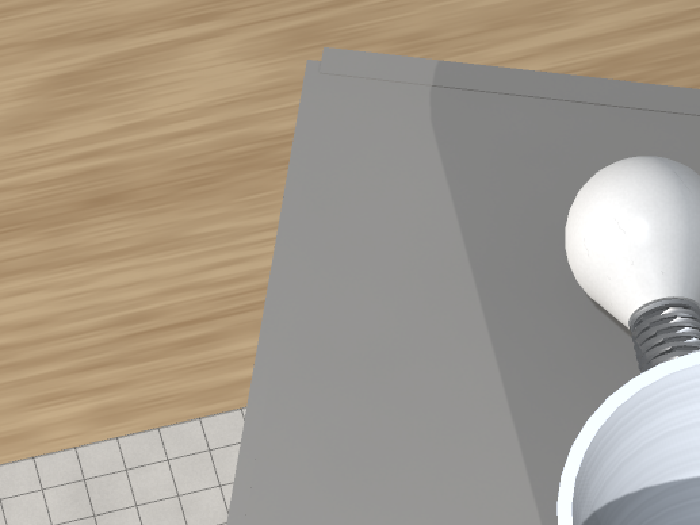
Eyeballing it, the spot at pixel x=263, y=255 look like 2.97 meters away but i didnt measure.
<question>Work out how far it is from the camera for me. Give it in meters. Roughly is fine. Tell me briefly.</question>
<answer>Measured from the camera, the spot at pixel x=263, y=255 is 2.52 meters away.</answer>
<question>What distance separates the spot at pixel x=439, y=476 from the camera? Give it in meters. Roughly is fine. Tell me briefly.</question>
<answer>Along the camera's viewing axis, the spot at pixel x=439, y=476 is 0.96 meters out.</answer>
